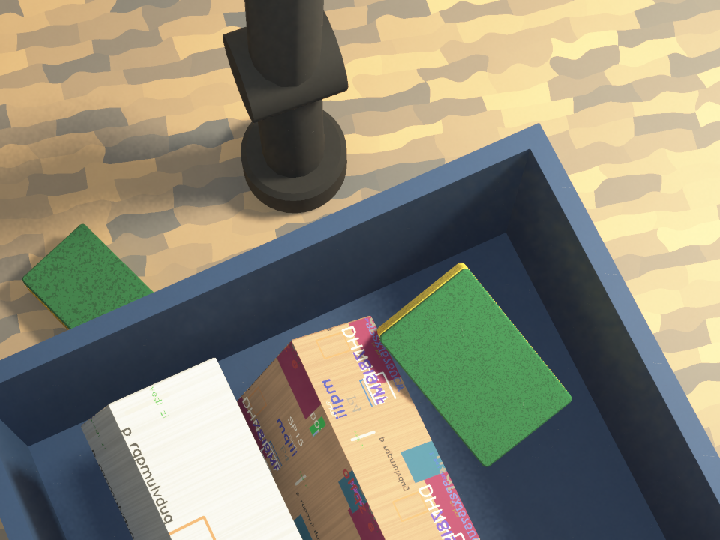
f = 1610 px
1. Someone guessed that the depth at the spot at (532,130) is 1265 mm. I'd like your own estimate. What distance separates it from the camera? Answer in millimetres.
1018 mm
